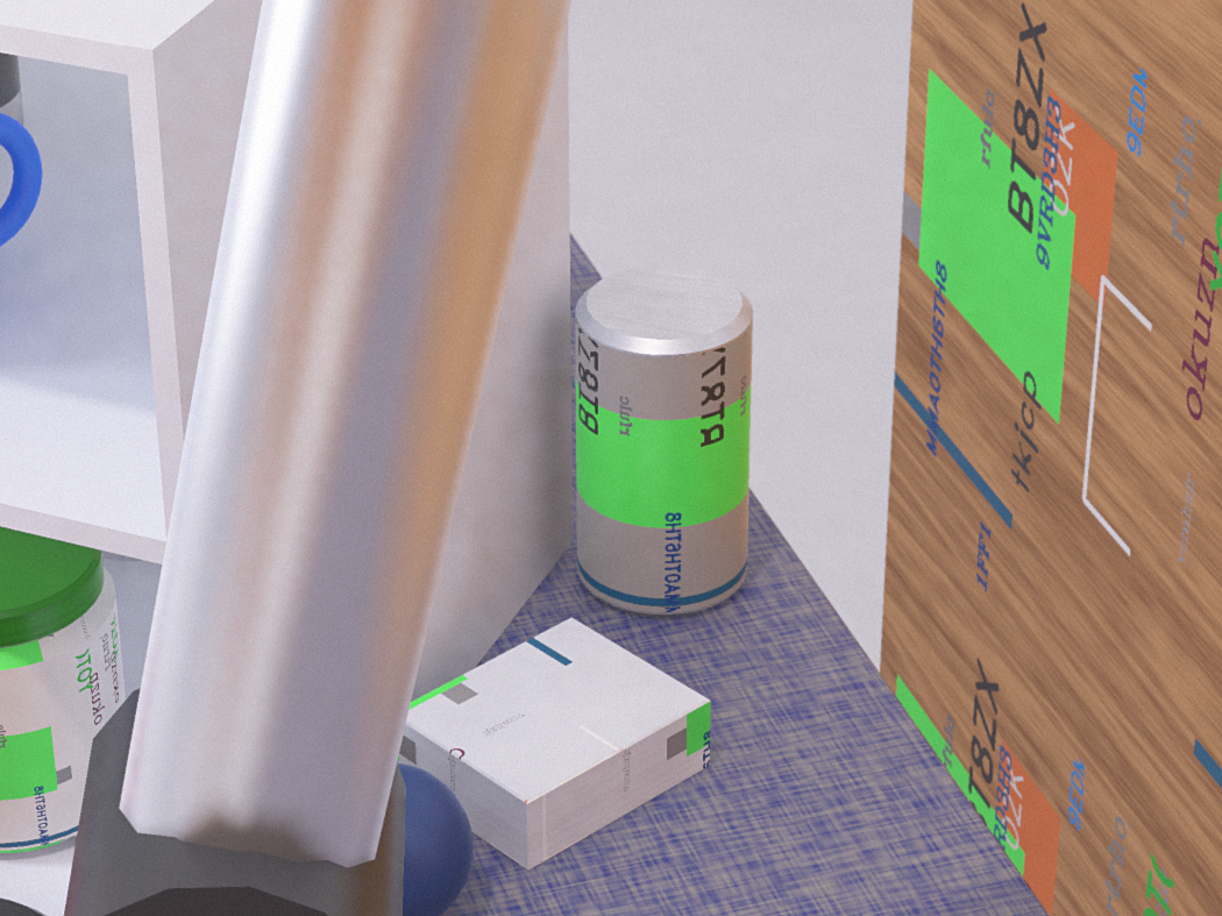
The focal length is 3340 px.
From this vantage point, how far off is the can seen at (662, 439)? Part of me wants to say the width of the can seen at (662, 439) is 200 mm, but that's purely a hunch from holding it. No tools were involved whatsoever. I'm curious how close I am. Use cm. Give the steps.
Physical span ≈ 6.5 cm
Edge pixels: (576, 441), (750, 441)
Span in pixels = 750 − 576 = 174 px
Depth = focal length × physical span / span in pixels = 3340 × 6.5 / 174 = 124.8 cm
